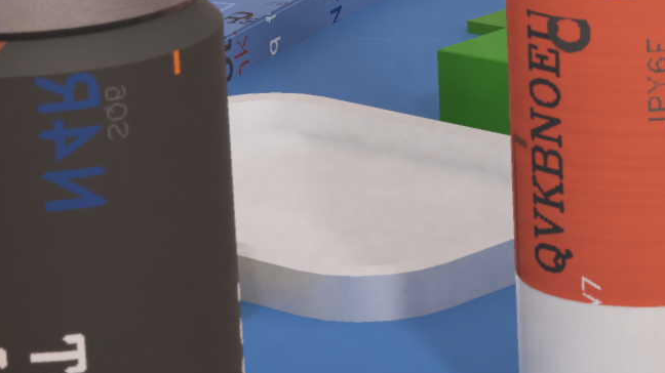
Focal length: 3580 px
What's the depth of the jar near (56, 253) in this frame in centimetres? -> 61.3 cm
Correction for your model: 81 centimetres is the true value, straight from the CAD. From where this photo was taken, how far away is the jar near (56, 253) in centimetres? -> 81 cm
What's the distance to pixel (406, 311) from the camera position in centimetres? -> 115.7 cm
